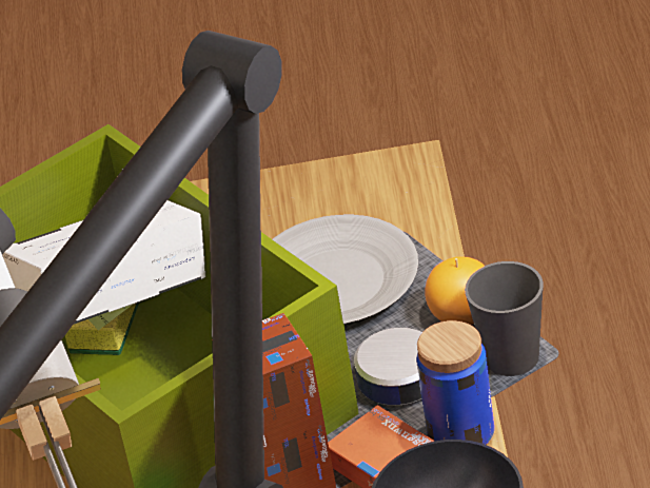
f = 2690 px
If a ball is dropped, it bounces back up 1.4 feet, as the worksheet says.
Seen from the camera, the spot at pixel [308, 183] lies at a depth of 9.7 feet.
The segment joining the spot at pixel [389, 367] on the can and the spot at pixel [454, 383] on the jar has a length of 0.5 feet.
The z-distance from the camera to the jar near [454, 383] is 8.3 feet.
